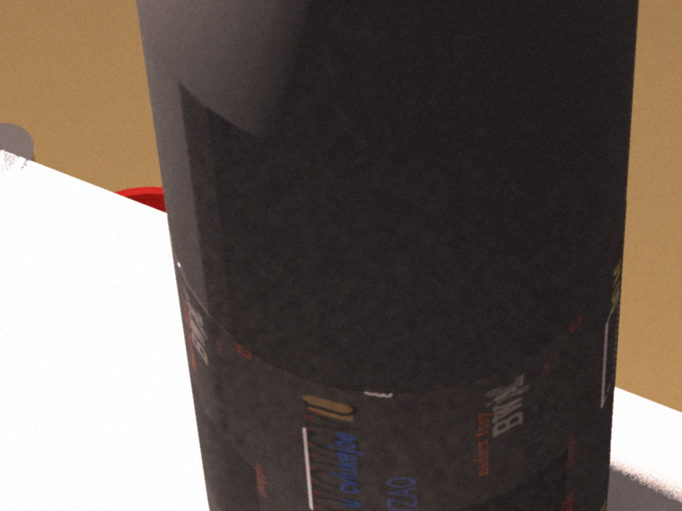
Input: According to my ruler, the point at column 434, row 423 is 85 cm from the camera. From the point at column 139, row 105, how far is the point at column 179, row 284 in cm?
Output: 89.1 cm
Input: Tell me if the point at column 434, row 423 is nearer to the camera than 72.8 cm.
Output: no
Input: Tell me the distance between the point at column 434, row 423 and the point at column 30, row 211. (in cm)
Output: 28.6 cm
